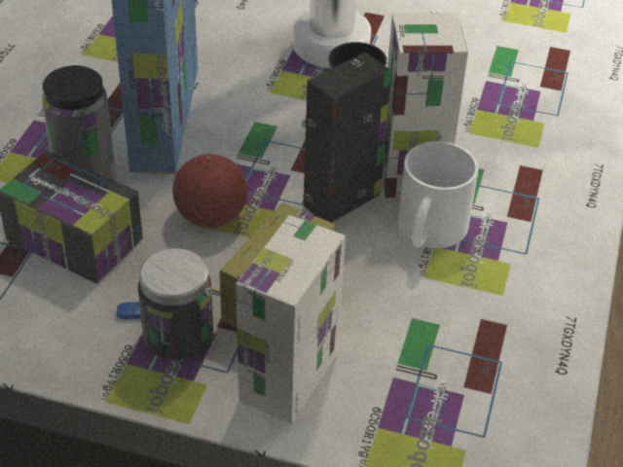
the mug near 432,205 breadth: 0.077 meters.
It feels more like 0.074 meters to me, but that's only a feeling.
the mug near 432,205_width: 0.077 meters.
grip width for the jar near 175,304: 0.068 meters.
